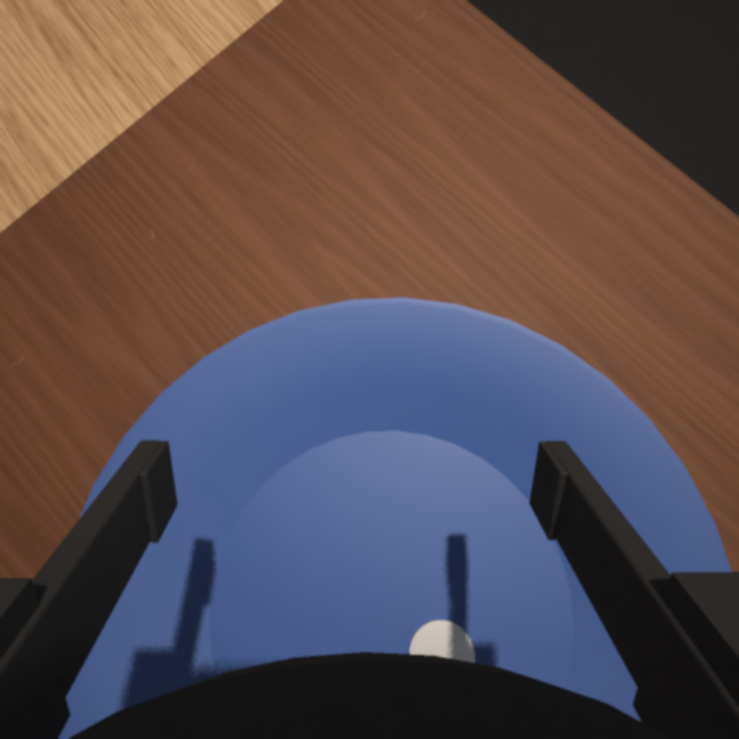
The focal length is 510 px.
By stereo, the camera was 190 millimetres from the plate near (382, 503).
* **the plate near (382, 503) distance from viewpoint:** 190 millimetres
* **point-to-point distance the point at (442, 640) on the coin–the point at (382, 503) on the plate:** 51 millimetres
